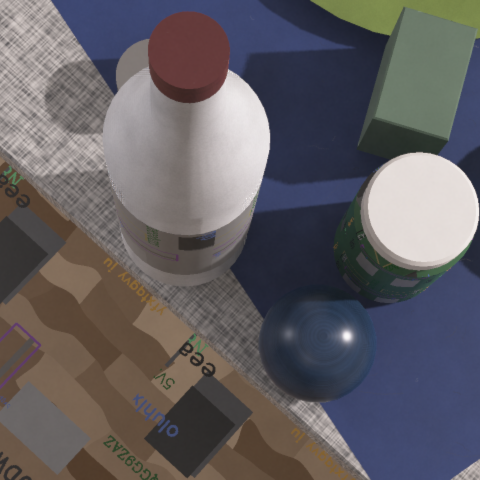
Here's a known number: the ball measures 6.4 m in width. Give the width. I think there's been a mix-up: it looks like 6.4 cm, not 6.4 m.
